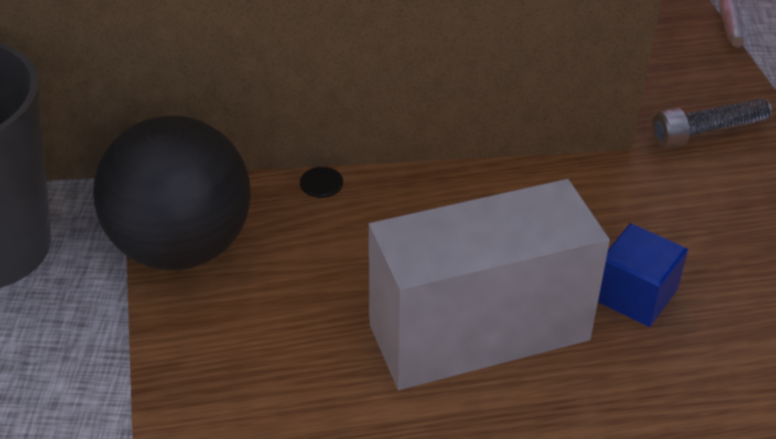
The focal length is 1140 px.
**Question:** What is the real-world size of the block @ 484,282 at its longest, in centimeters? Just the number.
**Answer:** 9.7

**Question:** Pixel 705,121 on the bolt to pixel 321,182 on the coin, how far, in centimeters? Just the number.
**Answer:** 19.3

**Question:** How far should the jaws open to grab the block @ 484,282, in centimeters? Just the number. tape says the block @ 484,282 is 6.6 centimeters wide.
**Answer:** 6.6

